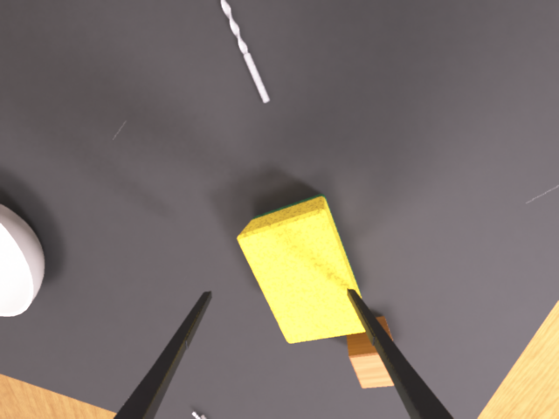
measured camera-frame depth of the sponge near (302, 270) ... 0.13 meters
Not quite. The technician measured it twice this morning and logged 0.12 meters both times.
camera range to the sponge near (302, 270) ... 0.12 meters
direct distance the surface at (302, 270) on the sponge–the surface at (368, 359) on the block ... 0.07 meters
